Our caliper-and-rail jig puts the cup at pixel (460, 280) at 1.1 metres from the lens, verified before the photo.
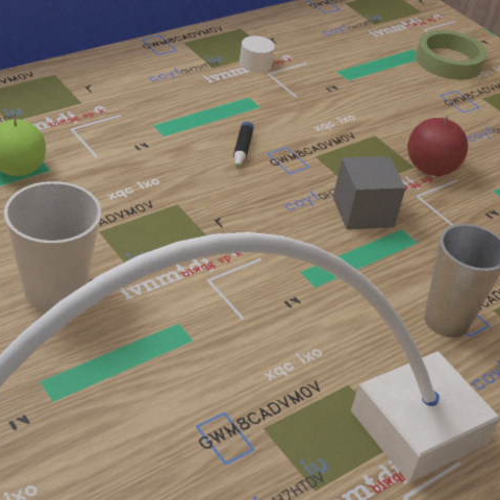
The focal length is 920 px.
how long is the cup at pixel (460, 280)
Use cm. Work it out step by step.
Distance: about 110.0 cm (given)
Endpoints: (452, 337), (480, 226)
Apparent span = sqrt((480 - 452)^2 + (337 - 226)^2) = 114 px
Real span = distance * apparent span / focal length = 110.0 * 114 / 920 = 13.6 cm
